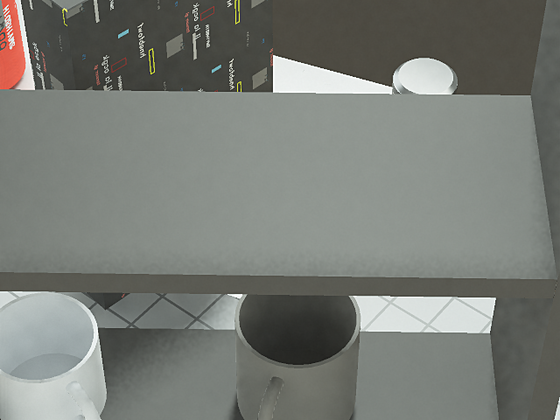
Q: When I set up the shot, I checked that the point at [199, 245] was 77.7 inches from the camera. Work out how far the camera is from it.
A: 77.7 inches.
